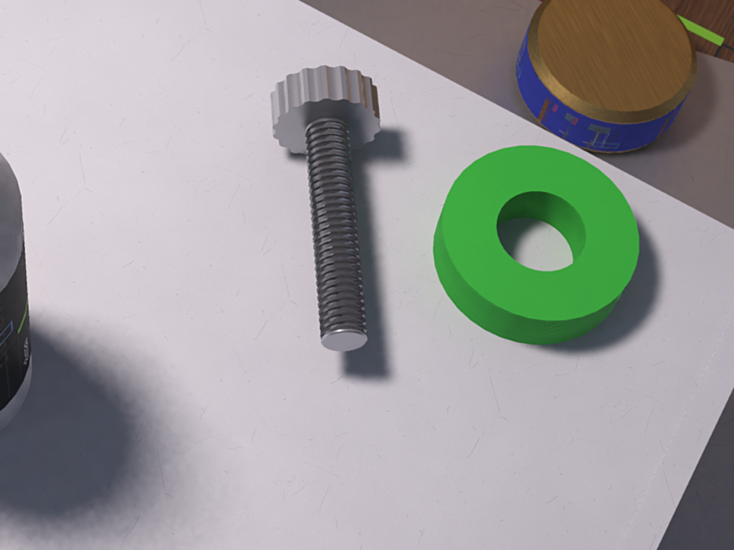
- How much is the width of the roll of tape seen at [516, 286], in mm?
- 69mm
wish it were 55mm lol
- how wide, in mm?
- 69mm
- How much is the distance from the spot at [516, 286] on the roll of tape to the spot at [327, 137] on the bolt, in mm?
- 83mm
